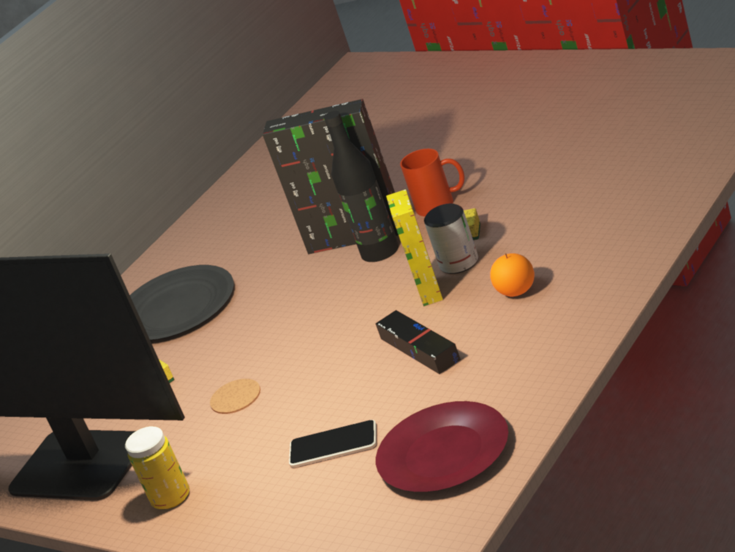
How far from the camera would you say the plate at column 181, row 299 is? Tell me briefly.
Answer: I'd estimate 3.34 meters.
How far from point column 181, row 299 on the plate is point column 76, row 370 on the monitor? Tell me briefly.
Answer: 0.55 meters or so.
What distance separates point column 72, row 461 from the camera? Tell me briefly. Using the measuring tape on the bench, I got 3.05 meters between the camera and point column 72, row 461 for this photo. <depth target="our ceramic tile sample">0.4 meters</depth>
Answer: It's 3.05 meters.
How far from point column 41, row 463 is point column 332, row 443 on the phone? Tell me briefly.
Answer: It comes to 0.57 meters.
